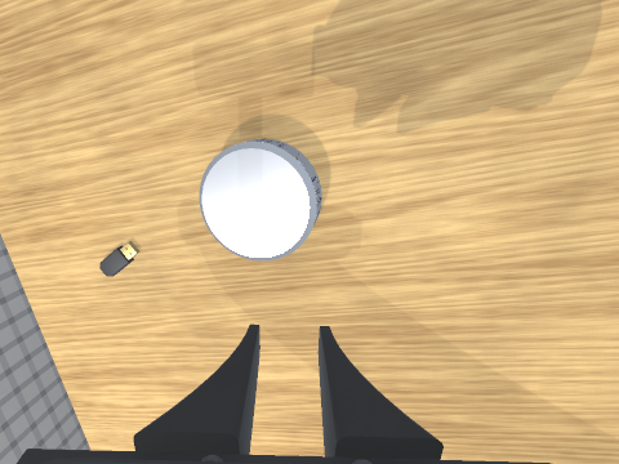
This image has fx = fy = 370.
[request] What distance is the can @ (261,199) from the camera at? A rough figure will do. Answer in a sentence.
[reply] The can @ (261,199) sits about 10 inches away.
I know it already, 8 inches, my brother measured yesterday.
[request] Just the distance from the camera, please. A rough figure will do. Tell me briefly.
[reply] 8 inches.
